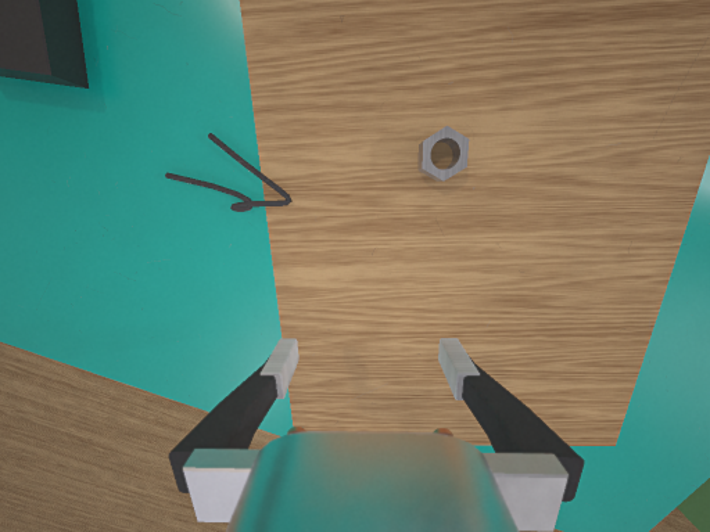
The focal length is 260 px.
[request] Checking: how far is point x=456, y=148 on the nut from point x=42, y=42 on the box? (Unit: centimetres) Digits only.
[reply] 22.6
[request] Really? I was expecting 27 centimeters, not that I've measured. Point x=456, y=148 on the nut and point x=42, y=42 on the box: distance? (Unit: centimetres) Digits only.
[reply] 22.6
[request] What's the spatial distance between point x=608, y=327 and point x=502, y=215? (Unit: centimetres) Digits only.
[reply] 12
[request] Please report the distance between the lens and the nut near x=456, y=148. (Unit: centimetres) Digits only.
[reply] 15.4
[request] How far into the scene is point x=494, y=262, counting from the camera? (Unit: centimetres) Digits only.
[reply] 18.2
